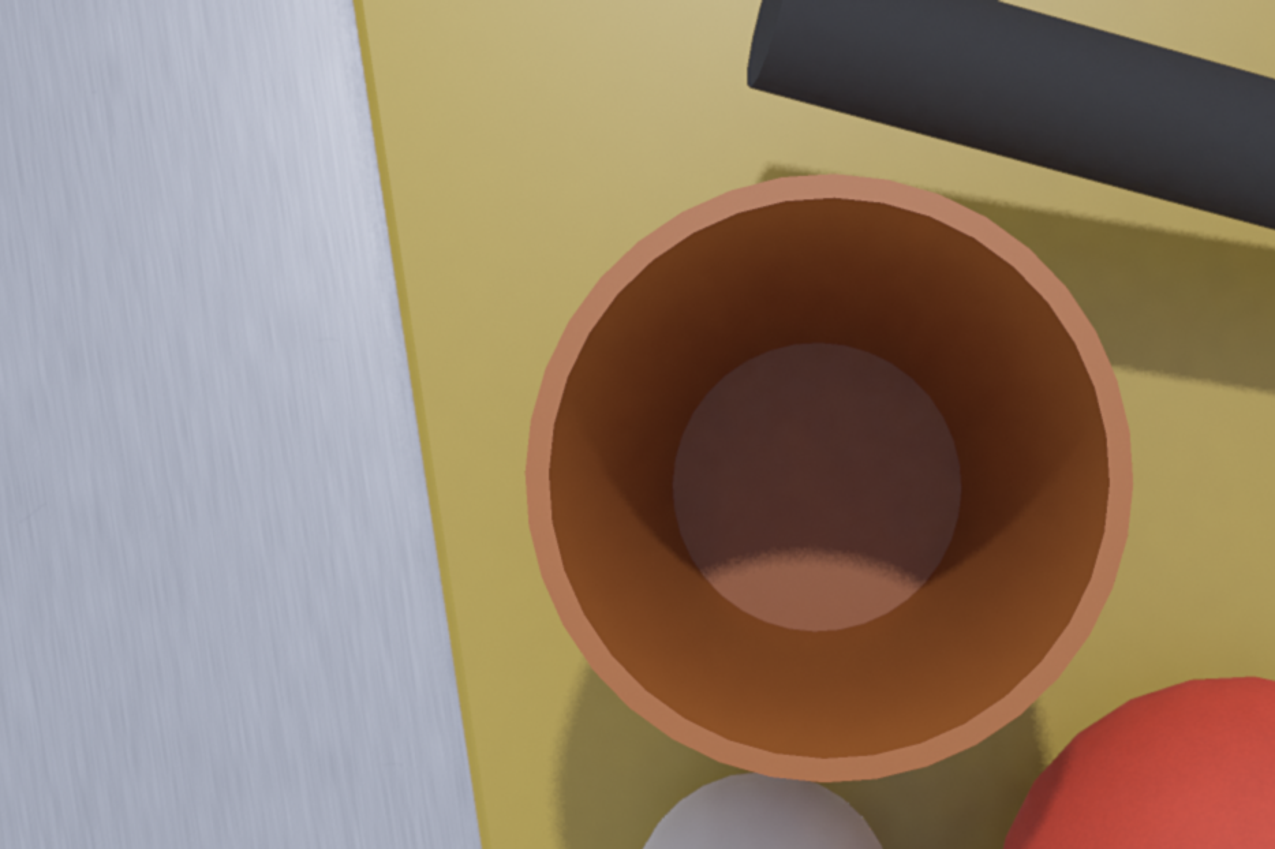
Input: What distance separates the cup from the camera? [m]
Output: approx. 0.458 meters
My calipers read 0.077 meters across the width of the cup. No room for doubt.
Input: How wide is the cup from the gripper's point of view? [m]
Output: 0.077 meters
